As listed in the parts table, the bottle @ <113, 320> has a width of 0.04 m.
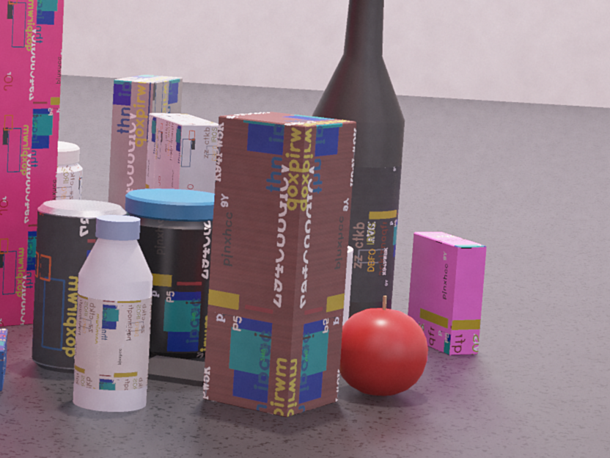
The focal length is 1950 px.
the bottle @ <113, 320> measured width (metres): 0.04
